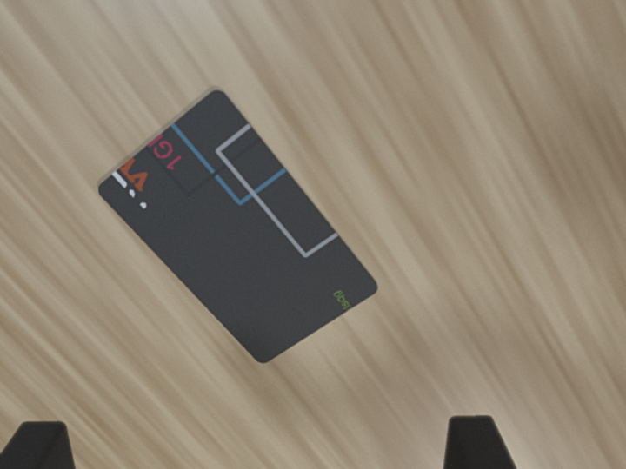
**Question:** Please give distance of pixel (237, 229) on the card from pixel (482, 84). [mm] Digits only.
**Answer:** 89

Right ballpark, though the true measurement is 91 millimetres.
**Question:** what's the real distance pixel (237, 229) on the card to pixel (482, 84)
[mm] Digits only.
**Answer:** 91

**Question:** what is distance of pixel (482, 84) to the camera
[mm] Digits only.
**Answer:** 163

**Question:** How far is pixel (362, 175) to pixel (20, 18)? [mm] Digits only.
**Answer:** 114

